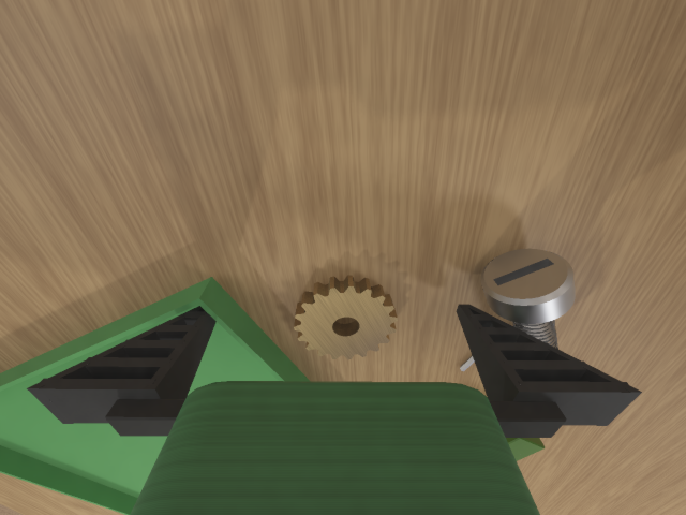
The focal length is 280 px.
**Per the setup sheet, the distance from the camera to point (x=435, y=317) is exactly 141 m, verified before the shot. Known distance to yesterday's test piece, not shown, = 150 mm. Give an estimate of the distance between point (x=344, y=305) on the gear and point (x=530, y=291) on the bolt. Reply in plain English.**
Just about 71 mm.

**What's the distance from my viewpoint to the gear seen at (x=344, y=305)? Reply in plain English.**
It's roughly 123 mm from the lens.

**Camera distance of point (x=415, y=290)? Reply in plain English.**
I'd say 131 mm.

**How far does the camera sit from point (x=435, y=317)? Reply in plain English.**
Roughly 141 mm. The 141 m figure must have the wrong number or unit.

